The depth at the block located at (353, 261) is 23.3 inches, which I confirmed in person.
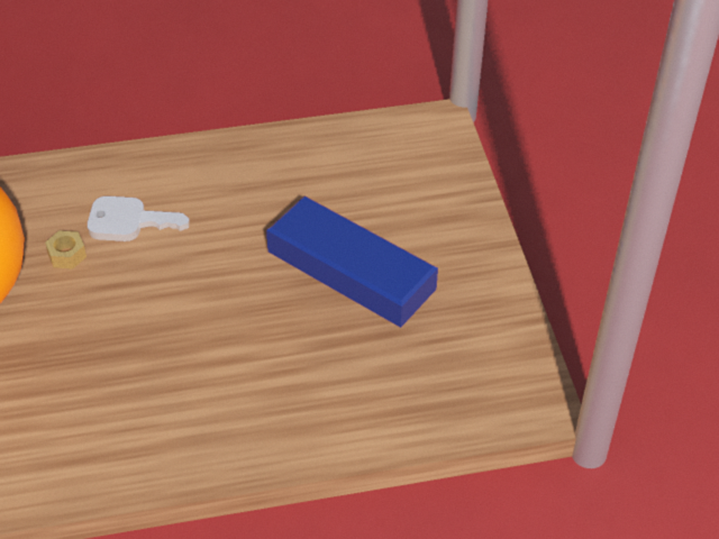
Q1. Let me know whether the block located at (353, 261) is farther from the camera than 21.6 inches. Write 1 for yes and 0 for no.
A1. 1

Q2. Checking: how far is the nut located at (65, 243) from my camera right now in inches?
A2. The camera is 24.3 inches from the nut located at (65, 243).

